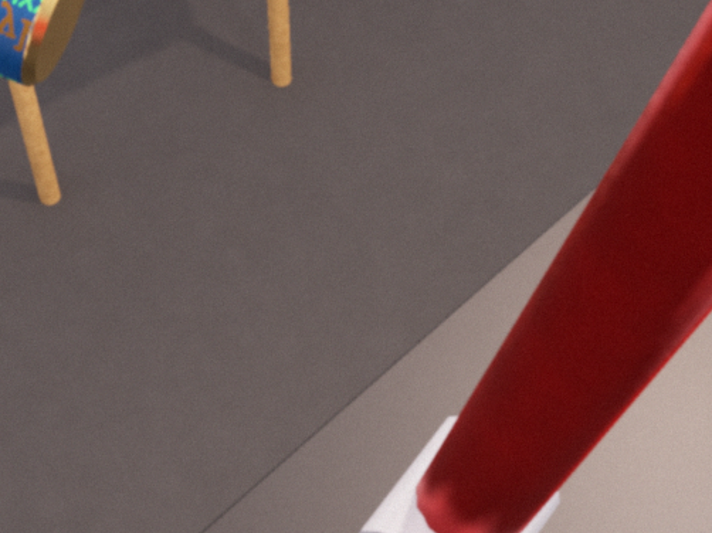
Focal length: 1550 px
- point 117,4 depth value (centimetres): 233
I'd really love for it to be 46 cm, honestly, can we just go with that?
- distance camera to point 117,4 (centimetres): 233
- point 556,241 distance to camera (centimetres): 102
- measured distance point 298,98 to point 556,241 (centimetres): 125
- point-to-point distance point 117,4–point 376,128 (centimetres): 46
